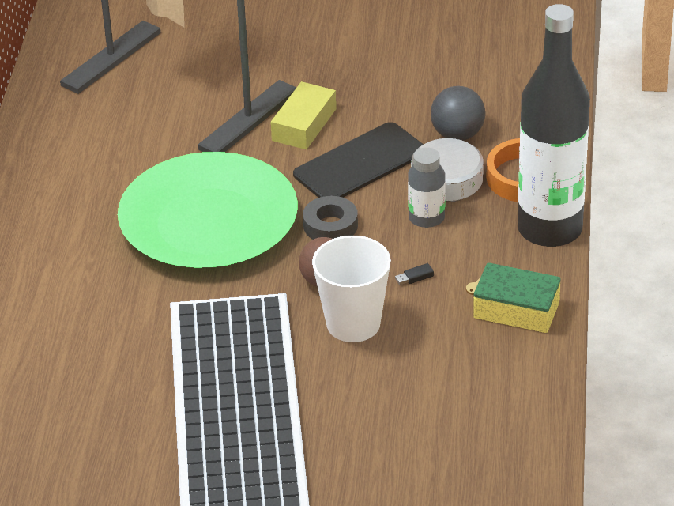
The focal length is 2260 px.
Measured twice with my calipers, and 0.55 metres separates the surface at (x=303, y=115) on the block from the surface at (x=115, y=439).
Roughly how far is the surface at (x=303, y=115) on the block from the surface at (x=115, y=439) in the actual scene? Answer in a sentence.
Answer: The straight-line distance between the surface at (x=303, y=115) on the block and the surface at (x=115, y=439) is 0.55 metres.
